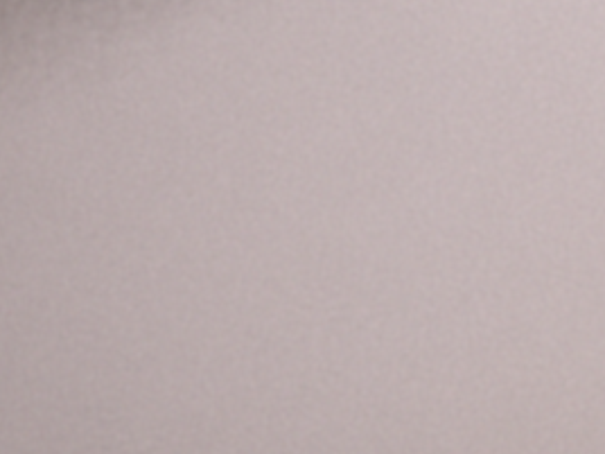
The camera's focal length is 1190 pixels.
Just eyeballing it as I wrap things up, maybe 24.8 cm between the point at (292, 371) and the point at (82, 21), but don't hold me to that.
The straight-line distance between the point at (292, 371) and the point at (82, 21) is 17 cm.
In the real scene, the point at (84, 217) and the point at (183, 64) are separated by 7.9 cm, point to point.
